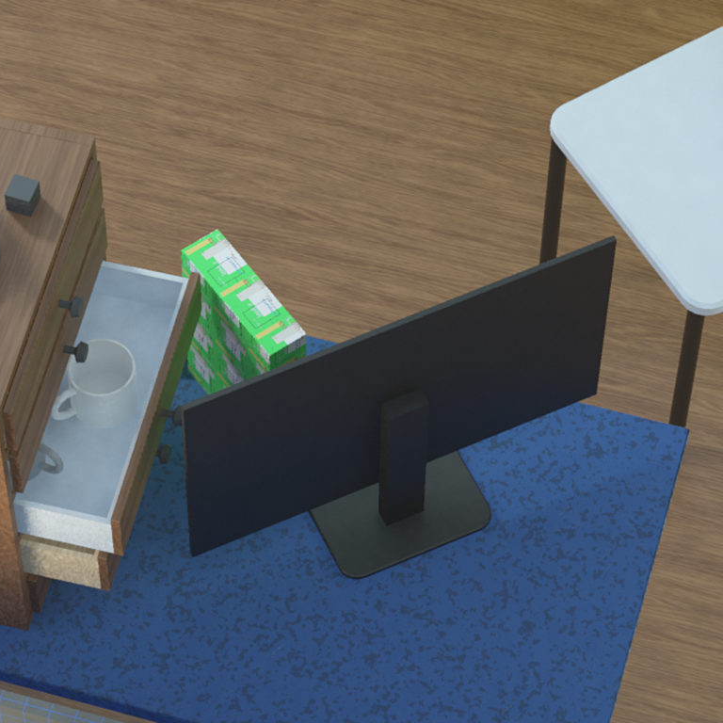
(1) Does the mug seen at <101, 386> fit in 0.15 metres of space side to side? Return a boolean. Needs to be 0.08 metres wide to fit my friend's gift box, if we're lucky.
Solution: True.
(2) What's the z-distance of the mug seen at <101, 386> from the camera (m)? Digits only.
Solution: 4.37
